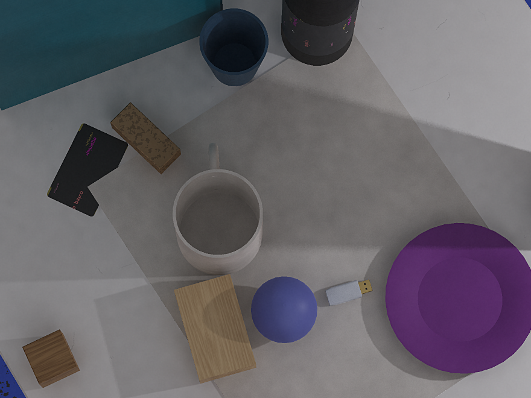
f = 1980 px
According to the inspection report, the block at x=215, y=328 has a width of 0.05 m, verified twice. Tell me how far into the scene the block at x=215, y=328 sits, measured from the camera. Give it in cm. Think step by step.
Real size ≈ 5.0 cm (from the question)
Opposite edges: (187, 336), (243, 320)
Size in pixels = sqrt((243 - 187)^2 + (336 - 320)^2) = 58 px
Depth = focal length * real size / size in pixels = 1980 * 5.0 / 58 = 170.7 cm
